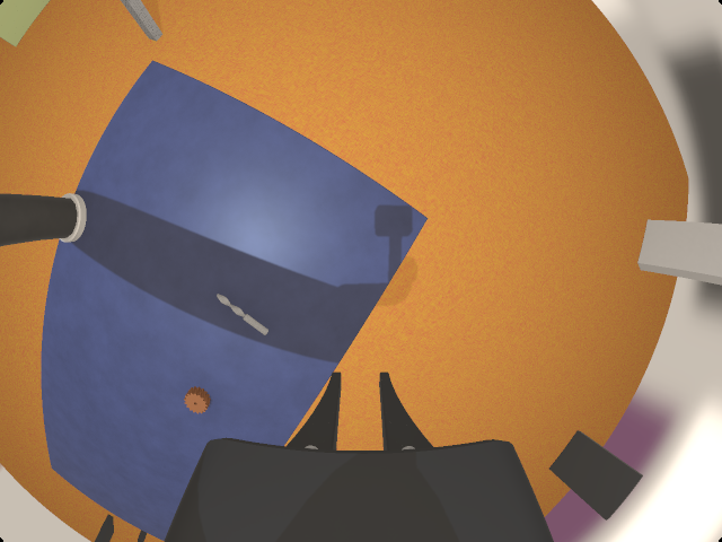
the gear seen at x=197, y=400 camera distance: 386 mm
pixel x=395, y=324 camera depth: 1280 mm
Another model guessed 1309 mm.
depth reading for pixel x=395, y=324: 1280 mm
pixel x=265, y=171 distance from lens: 388 mm
